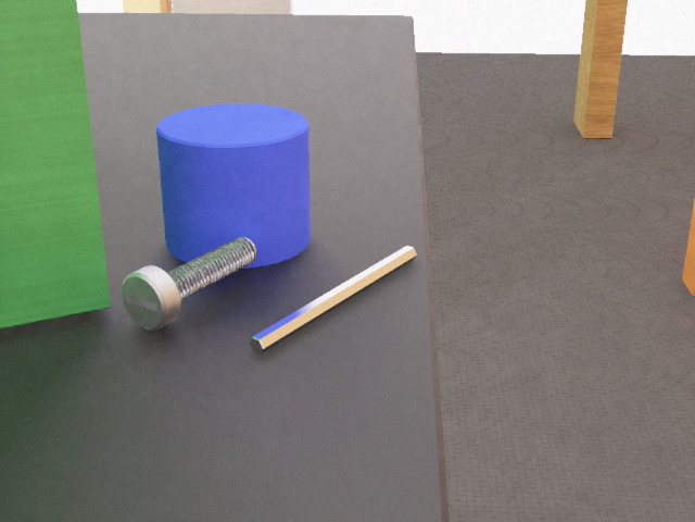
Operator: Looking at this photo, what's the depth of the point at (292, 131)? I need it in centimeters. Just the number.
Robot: 33.4
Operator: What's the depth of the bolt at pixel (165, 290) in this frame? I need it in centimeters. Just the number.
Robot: 28.9
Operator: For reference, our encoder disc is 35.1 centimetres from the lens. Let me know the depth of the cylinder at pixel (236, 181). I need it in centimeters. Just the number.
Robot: 32.4
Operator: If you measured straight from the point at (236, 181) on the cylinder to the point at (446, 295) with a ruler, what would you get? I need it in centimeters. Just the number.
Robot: 189.3
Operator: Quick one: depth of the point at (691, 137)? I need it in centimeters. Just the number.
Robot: 332.6
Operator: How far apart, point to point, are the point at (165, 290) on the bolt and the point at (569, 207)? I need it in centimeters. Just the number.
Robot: 251.9
